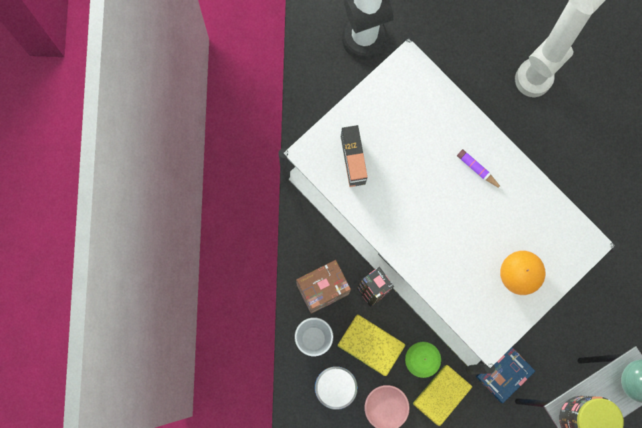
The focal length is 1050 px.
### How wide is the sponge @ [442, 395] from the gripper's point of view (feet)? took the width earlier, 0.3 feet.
0.3 feet

